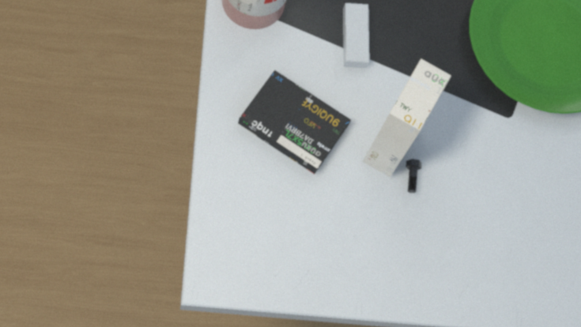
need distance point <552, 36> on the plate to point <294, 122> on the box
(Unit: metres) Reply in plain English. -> The 3D distance between point <552, 36> on the plate and point <294, 122> on the box comes to 0.4 m.
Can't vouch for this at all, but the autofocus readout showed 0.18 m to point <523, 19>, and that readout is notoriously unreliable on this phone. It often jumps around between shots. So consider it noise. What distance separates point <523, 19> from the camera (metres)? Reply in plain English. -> The camera is separated from point <523, 19> by 1.71 m.
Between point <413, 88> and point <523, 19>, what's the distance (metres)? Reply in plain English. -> The segment joining point <413, 88> and point <523, 19> has a length of 0.33 m.
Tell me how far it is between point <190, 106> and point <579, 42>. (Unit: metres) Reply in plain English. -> In the real scene, point <190, 106> and point <579, 42> are separated by 1.06 m, point to point.
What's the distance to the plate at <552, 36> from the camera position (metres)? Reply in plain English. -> Along the camera's viewing axis, the plate at <552, 36> is 1.71 m out.
